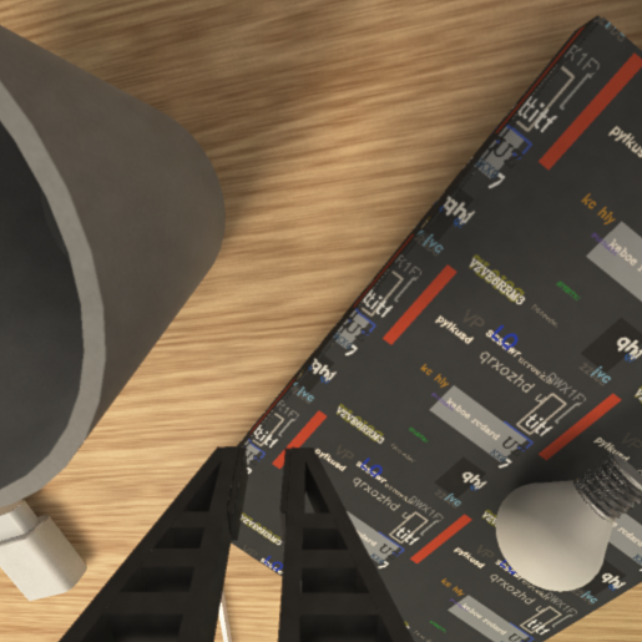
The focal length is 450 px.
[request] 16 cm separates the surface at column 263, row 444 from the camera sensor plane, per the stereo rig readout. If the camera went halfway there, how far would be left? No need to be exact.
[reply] 8 cm
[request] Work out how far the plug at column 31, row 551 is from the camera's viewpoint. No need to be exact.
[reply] ~20 cm
